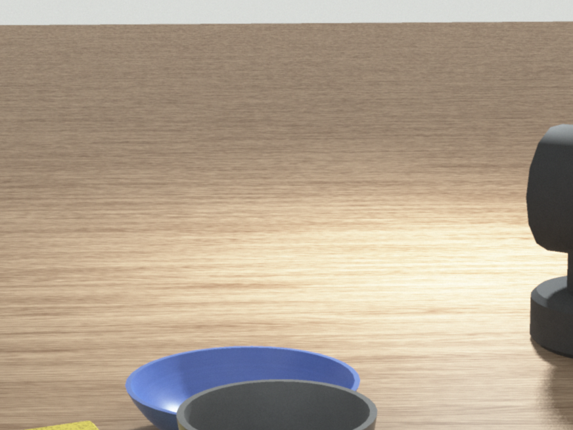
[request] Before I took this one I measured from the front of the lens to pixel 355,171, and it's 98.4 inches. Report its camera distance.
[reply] 98.4 inches.
